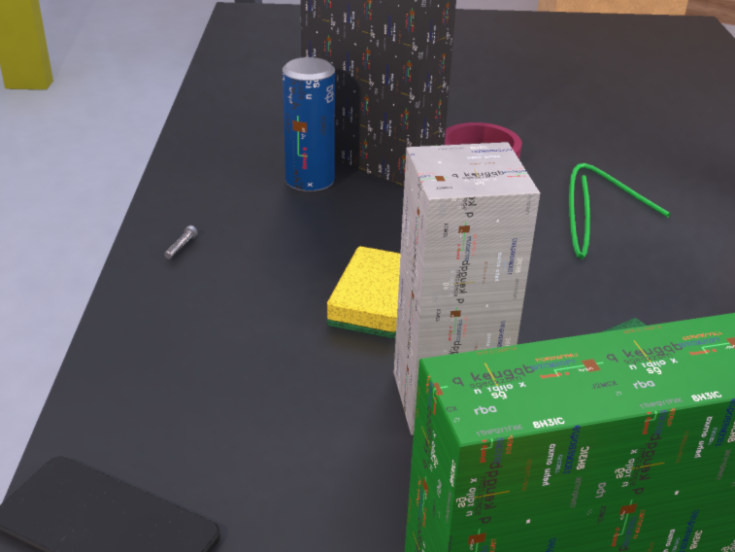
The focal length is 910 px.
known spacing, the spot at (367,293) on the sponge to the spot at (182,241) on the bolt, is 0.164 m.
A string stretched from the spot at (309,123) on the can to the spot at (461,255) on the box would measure 0.305 m.
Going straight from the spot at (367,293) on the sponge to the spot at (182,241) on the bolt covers 0.164 m.
